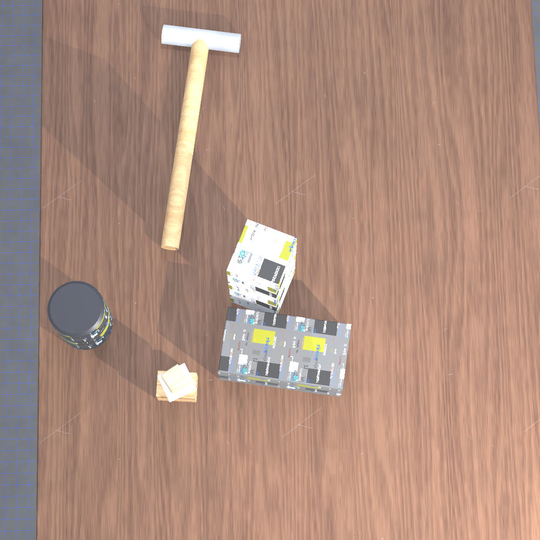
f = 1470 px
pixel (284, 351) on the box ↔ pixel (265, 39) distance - 0.5 m.
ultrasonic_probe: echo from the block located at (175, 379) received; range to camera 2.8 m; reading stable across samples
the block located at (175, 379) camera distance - 2.8 m.
